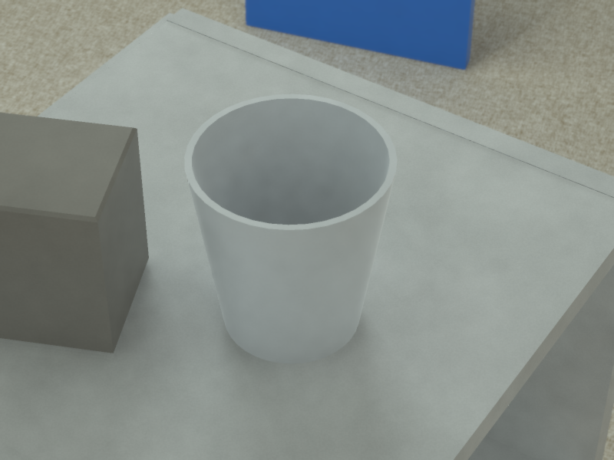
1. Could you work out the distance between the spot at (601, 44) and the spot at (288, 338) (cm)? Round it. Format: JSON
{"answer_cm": 246}
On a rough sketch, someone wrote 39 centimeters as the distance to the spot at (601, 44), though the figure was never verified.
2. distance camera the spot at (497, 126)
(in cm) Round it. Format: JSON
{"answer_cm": 282}
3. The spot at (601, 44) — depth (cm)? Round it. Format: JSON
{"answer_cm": 301}
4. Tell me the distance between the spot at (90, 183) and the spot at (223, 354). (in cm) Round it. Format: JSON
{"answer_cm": 10}
